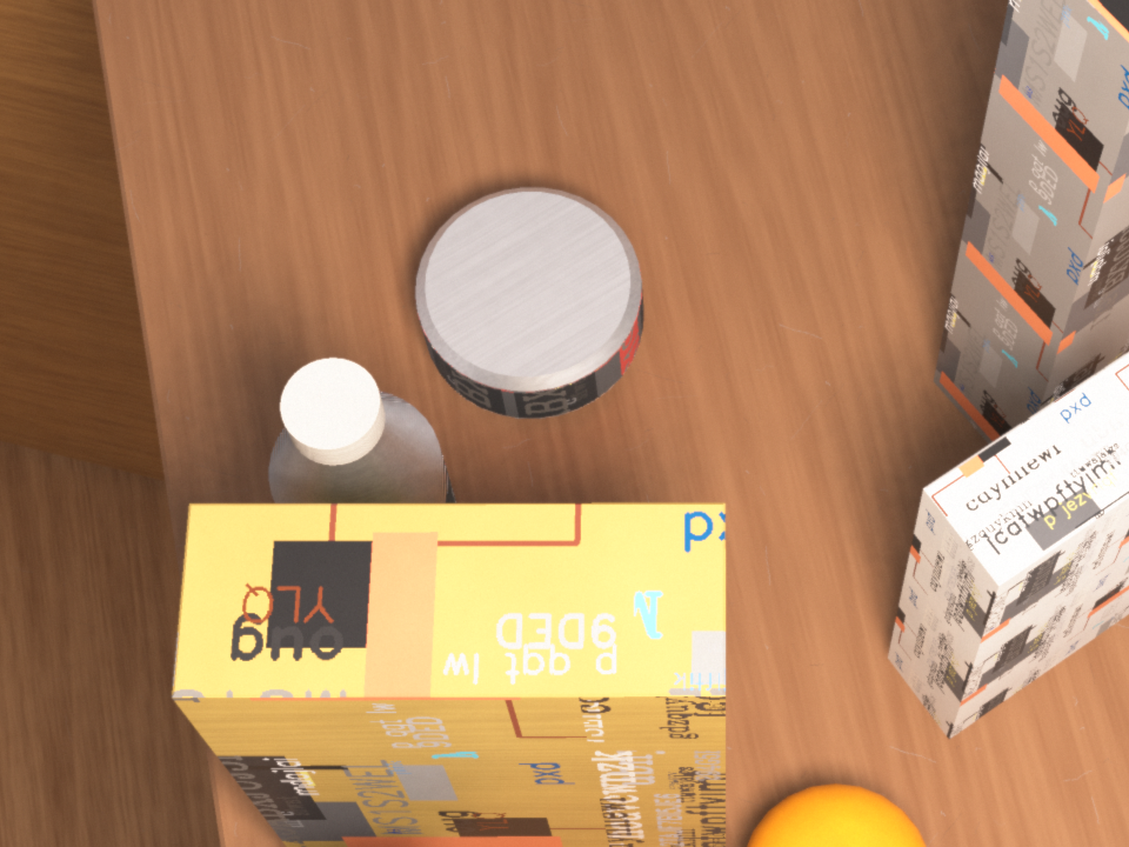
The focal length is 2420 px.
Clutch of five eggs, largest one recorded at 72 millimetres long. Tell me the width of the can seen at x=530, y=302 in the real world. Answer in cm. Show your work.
Depth ≈ 90.4 cm
Opposite edges: (419, 319), (641, 287)
Apparent size = √((641 − 419)² + (319 − 287)²) = 224 px
Actual size = depth × apparent size / focal length = 90.4 × 224 / 2420 = 8.4 cm
